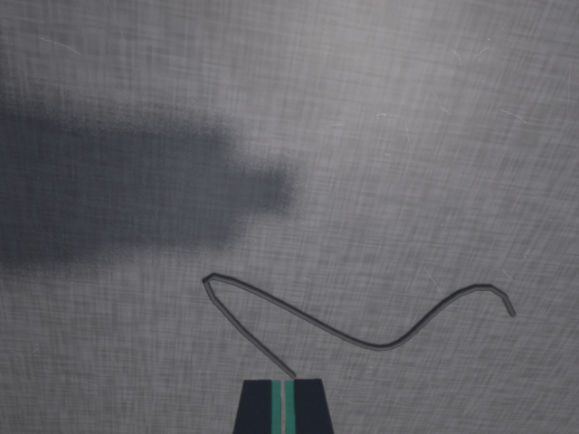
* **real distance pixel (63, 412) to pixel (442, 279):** 0.245 m
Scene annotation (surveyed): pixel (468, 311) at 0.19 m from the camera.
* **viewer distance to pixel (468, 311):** 0.19 m
